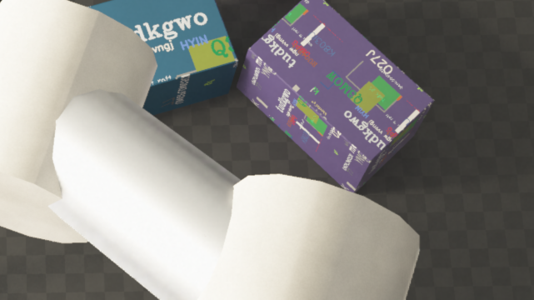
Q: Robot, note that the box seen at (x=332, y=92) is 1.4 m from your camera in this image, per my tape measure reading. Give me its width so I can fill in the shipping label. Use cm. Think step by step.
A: Depth = 140.0 cm (as stated)
Opposite edges: (269, 31), (397, 151)
Size in the image = √((397 − 269)² + (151 − 31)²) = 175 px
Focal length ≈ 1960 px
Actual size = depth × size in the image / focal length = 140.0 × 175 / 1960 = 12.5 cm
